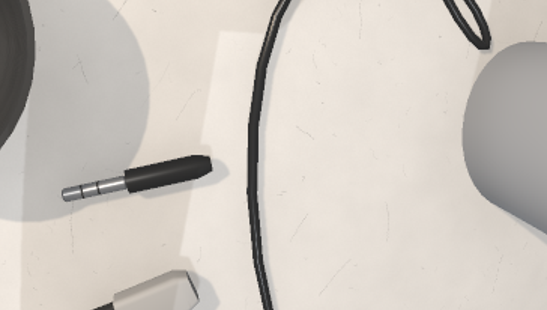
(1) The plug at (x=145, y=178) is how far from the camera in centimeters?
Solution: Maybe 22.5 centimetres.
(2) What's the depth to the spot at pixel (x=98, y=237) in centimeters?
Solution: 23.7 centimetres from the camera.
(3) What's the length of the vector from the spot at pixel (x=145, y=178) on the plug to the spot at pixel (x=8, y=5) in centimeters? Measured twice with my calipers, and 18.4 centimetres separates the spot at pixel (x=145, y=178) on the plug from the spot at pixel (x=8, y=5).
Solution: It's 18.4 centimetres, as stated.
